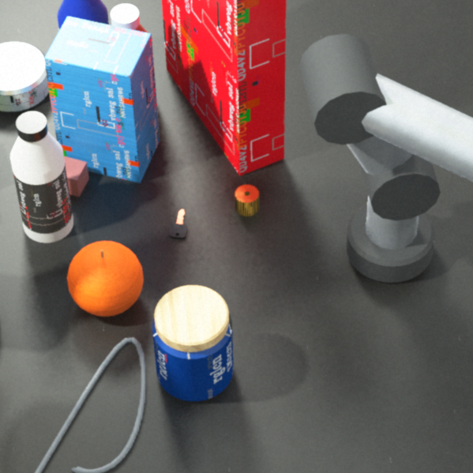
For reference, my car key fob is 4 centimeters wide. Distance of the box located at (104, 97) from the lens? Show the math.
Physical size ~ 11.0 cm
Edge pixels: (51, 103), (155, 95)
Apparent size = sqrt((155 - 51)**2 + (103 - 95)**2) = 104 px
Focal length ~ 1560 px
Depth = focal length * physical size / apparent size = 1560 * 11.0 / 104 = 165.0 cm
